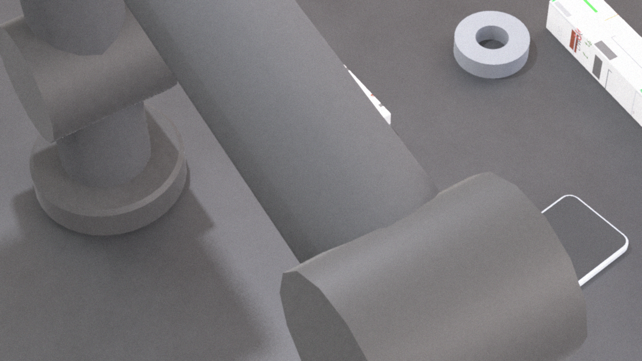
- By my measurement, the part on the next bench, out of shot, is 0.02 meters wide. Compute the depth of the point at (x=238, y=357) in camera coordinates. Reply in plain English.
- Estimated at 1.236 meters.
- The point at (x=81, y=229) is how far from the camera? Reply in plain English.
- 1.312 meters, roughly.
